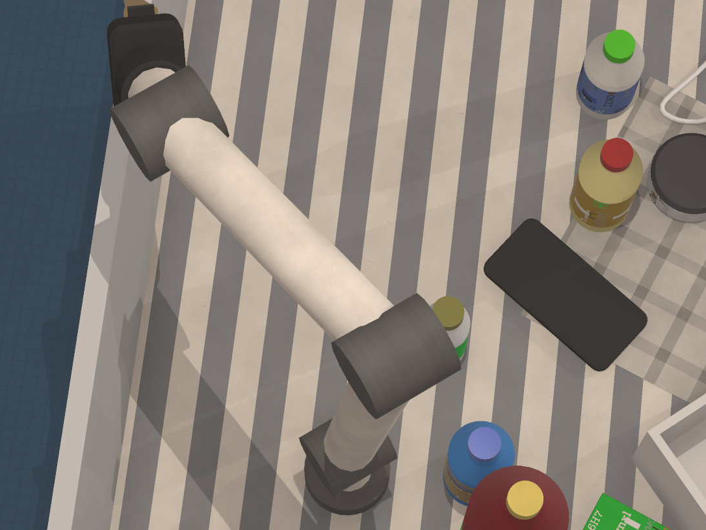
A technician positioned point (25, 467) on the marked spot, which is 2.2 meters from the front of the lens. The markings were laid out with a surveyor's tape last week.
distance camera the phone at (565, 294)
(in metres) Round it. 1.7 meters.
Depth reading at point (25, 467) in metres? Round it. The stated value is 2.2 meters.
